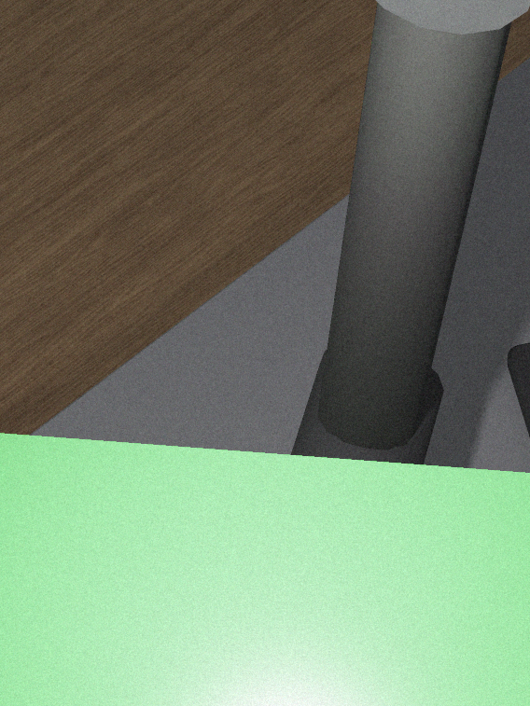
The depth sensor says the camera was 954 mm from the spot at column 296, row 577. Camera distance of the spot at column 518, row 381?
1602 mm
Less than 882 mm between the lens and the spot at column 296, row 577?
no
